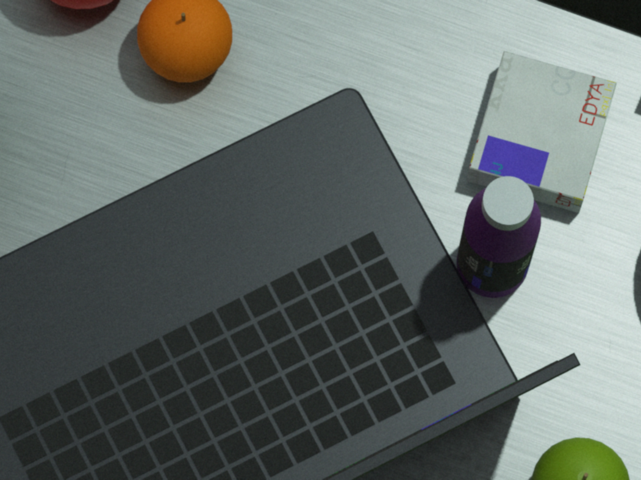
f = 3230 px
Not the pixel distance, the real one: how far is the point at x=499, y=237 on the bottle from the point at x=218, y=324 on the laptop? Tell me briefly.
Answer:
About 0.2 m apart.
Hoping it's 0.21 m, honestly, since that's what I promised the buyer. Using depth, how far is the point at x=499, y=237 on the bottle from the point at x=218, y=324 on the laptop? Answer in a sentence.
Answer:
I get 0.2 m.
